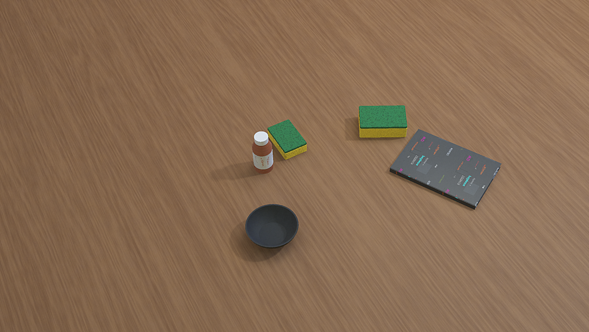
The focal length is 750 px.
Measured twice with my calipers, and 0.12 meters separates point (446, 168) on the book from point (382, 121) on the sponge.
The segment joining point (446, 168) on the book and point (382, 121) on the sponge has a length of 0.12 meters.
